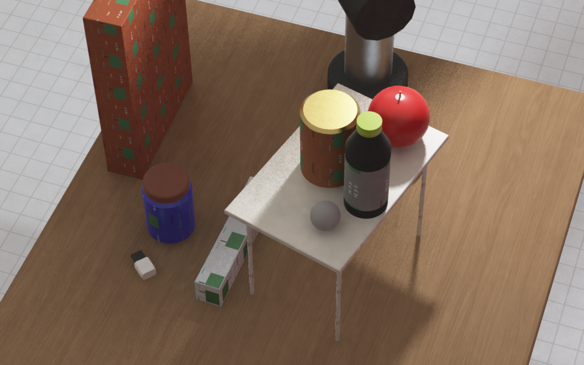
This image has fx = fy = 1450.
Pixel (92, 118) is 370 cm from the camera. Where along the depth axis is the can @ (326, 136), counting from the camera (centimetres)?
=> 201
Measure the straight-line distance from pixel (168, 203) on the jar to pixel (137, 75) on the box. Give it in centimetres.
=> 20
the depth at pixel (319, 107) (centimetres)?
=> 203
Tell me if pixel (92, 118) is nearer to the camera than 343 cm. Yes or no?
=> no
